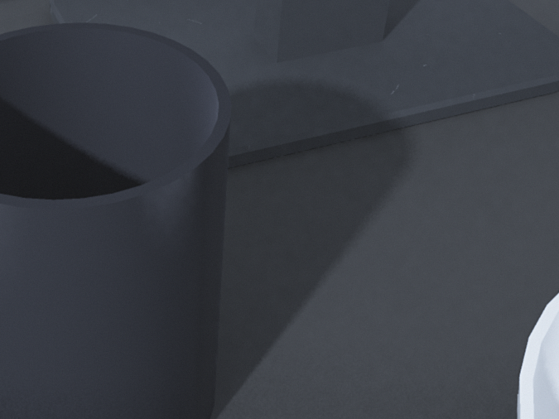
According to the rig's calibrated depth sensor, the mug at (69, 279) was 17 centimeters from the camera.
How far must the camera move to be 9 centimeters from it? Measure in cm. 8 centimeters
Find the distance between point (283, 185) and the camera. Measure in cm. around 32 centimeters
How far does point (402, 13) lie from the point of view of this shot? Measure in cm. around 40 centimeters
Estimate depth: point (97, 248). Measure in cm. around 17 centimeters
